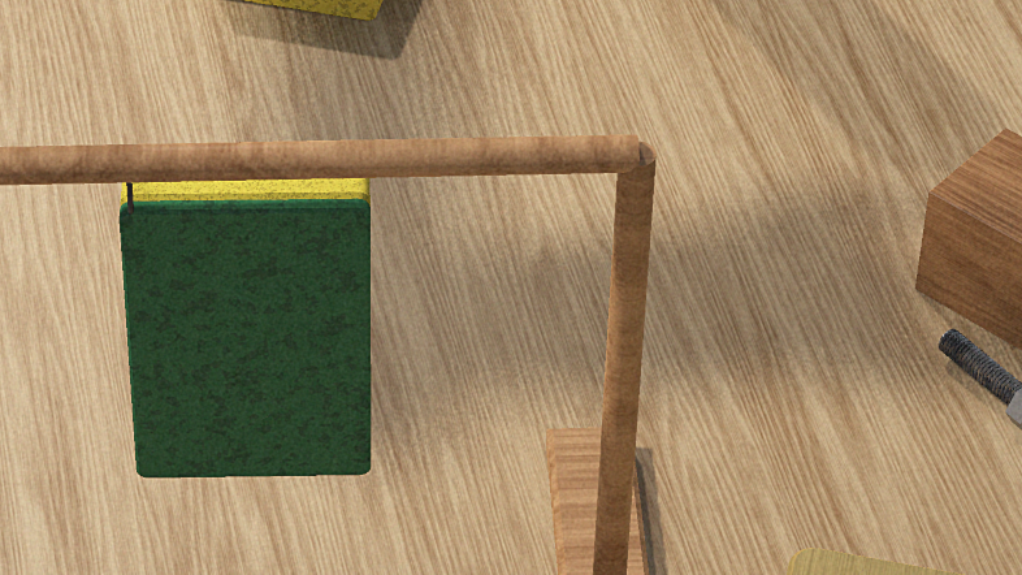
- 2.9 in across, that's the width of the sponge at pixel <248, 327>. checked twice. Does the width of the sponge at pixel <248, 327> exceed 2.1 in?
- yes
